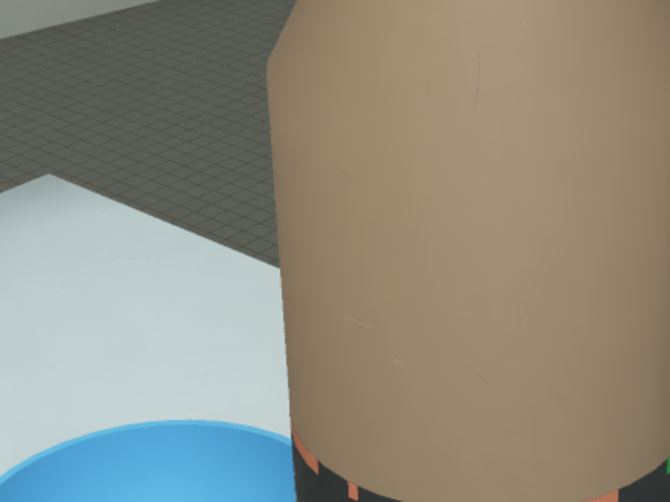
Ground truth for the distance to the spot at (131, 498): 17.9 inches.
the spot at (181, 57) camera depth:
110.4 inches
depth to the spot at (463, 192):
9.5 inches
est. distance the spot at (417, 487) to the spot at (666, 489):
1.8 inches
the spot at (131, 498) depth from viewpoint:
17.9 inches
